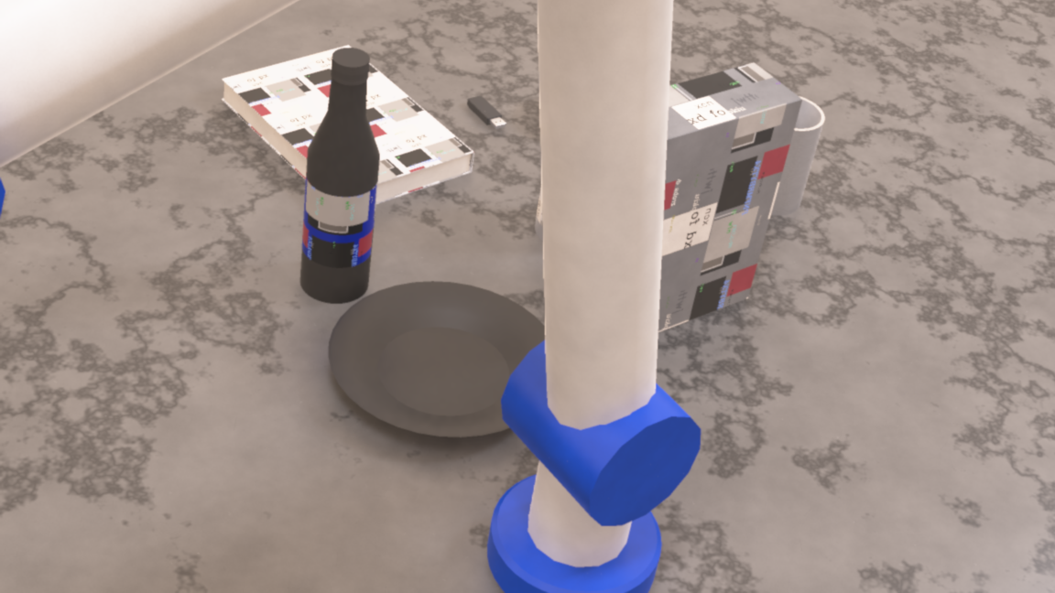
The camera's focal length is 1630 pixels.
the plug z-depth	5.5 ft
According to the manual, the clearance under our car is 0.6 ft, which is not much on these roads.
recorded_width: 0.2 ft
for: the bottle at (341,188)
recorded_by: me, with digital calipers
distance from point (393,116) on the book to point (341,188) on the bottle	1 ft
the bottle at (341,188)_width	0.2 ft
